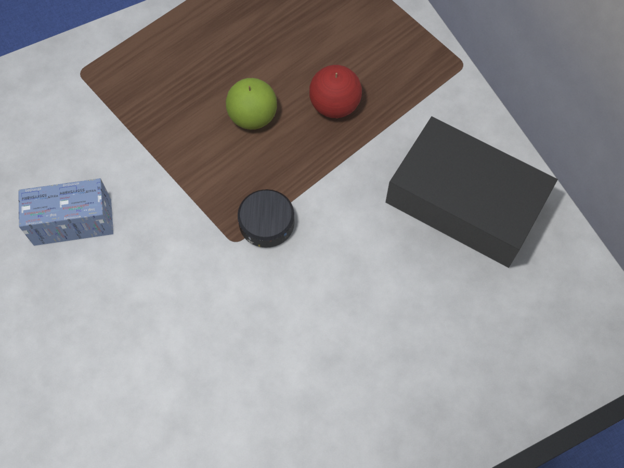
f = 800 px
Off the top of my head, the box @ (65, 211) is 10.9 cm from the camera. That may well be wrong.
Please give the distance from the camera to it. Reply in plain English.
I'd say 115.8 cm.
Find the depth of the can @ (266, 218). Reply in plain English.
It's 119.2 cm away.
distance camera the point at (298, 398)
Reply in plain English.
About 111.8 cm from the camera.
